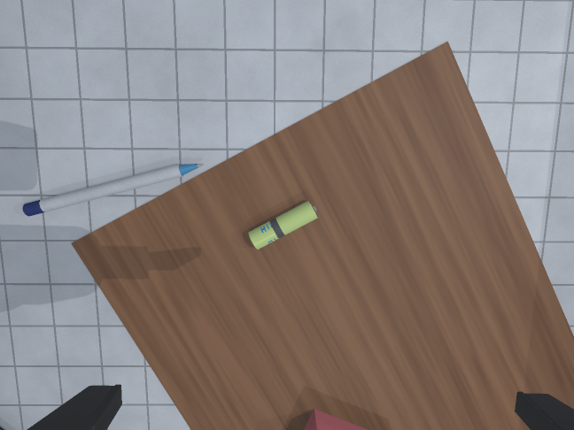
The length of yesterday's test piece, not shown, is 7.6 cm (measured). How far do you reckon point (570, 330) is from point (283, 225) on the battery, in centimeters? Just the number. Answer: 24.2
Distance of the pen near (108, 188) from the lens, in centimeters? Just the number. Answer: 30.4
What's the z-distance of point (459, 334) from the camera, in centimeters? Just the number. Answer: 33.8
